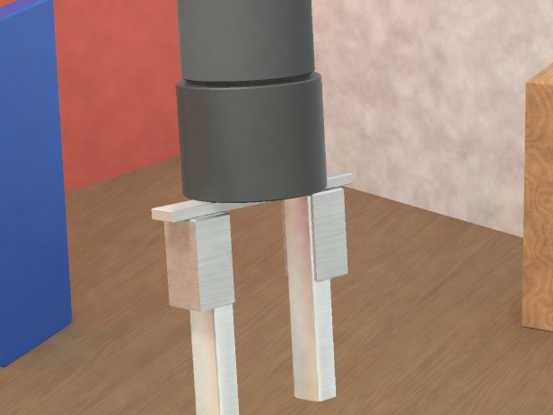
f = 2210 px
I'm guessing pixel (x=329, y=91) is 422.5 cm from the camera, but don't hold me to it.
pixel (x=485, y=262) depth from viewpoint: 437.4 cm
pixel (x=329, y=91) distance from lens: 478.5 cm
